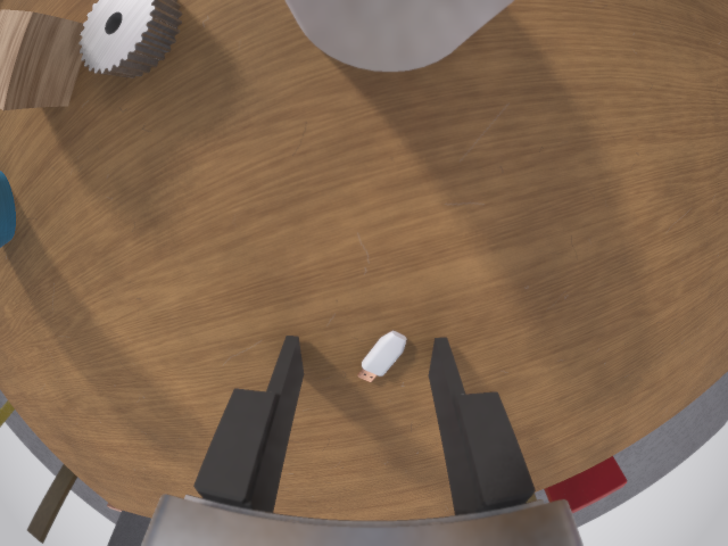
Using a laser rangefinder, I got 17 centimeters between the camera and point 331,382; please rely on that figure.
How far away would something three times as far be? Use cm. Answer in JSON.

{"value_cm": 51}

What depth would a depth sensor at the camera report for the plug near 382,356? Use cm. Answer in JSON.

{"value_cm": 15.4}

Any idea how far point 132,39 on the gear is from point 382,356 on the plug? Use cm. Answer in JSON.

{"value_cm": 18.7}

